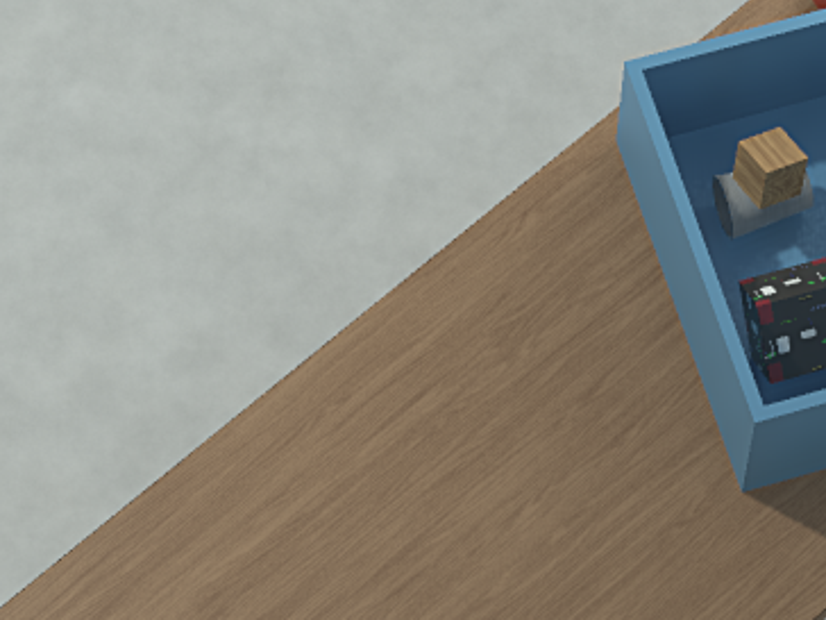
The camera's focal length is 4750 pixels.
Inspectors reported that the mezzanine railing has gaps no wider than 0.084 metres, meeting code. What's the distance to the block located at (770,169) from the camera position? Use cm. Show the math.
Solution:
Actual size ≈ 7.3 cm
Edges: (737, 180), (805, 155)
Size in pixels = sqrt((805 - 737)^2 + (180 - 155)^2) = 72 px
Distance = focal length * actual size / size in pixels = 4750 * 7.3 / 72 = 481.6 cm
